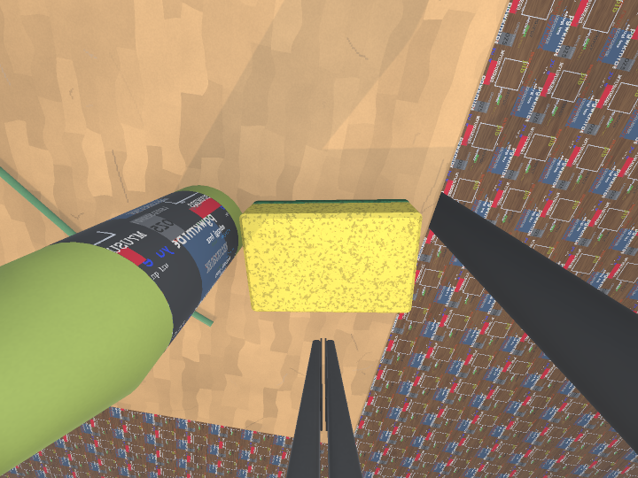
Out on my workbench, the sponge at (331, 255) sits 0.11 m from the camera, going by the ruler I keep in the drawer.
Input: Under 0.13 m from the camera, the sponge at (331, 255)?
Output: yes
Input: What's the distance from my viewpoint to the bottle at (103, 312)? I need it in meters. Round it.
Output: 0.05 m
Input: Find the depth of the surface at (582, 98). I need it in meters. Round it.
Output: 0.65 m
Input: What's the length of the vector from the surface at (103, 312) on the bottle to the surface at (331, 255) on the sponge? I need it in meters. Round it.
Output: 0.07 m
